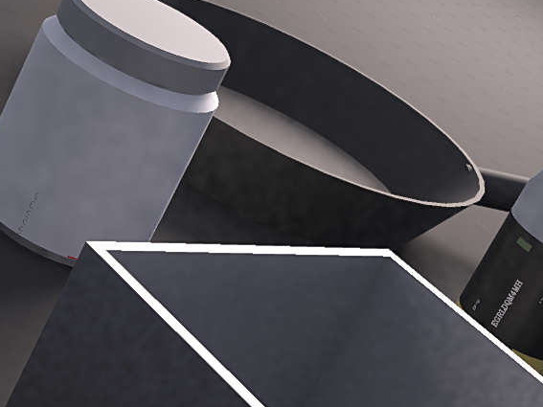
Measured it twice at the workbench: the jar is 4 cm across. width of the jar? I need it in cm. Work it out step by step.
Actual size = 4.0 cm (your figure)
So the width is 4.0 cm.
